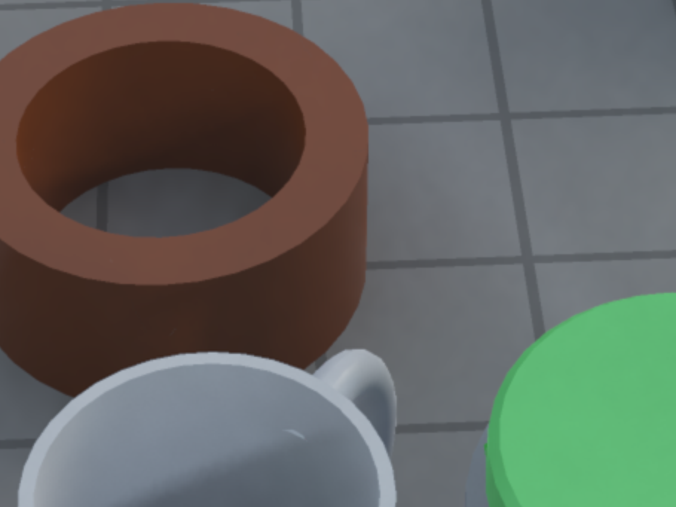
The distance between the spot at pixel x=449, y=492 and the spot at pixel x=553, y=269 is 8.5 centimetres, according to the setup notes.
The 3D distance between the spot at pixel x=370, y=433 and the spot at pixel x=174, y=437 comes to 5 centimetres.
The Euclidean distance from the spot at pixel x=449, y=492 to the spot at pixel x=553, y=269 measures 8.5 centimetres.
